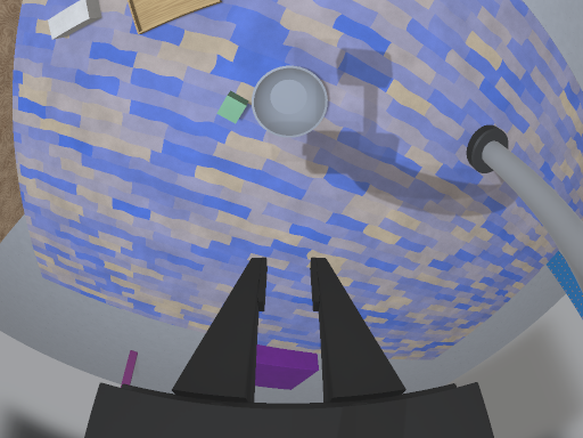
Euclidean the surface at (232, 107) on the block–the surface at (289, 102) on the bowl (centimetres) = 7.9
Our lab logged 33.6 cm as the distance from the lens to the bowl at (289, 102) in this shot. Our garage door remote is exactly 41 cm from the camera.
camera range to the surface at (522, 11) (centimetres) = 23.8
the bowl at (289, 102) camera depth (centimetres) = 33.6
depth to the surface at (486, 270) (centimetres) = 58.8
